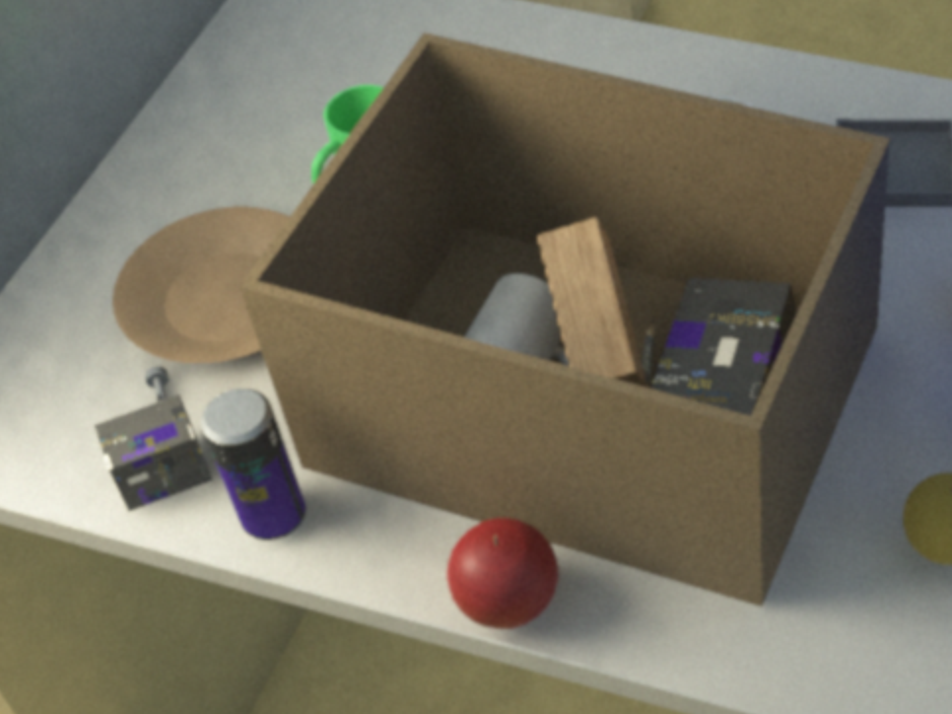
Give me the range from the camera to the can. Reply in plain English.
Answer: I'd estimate 1.33 m.
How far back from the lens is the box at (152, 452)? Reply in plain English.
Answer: Its depth is about 1.4 m.
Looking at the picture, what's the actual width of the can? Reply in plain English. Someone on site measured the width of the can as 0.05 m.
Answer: From what you told me, 0.05 m.
